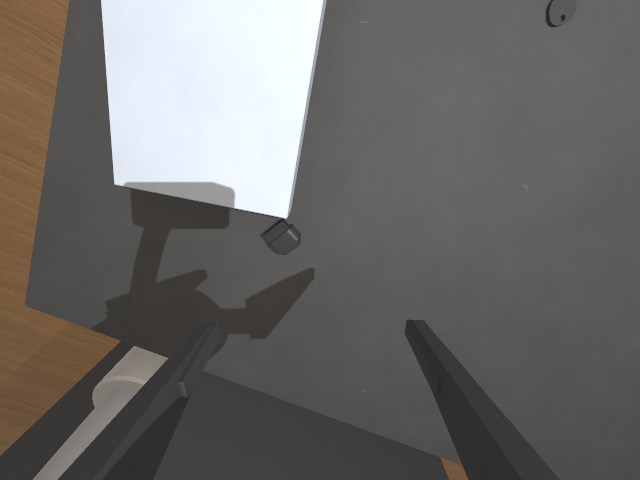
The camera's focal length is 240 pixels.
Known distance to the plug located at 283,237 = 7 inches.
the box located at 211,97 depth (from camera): 5 inches
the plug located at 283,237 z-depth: 7 inches
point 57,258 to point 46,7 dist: 36 inches
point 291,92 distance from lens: 5 inches
